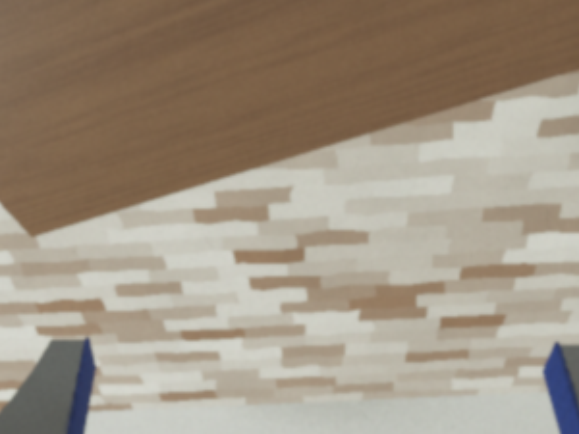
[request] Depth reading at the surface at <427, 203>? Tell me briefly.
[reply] The camera is 48.7 centimeters from the surface at <427, 203>.
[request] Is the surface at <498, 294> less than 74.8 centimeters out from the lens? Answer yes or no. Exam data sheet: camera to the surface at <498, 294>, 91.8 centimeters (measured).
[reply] No
